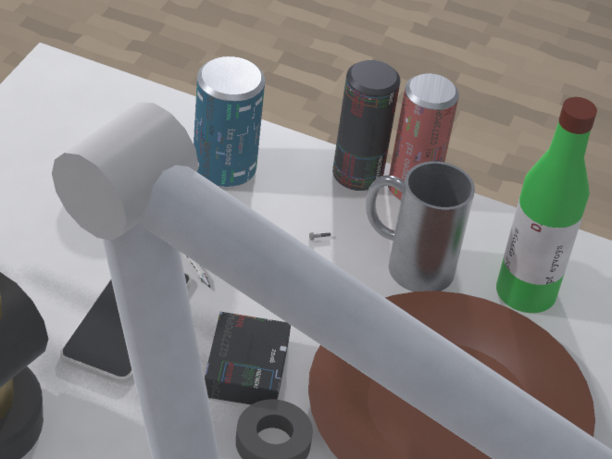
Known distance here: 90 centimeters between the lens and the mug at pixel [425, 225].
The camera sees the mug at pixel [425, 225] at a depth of 90 centimeters.
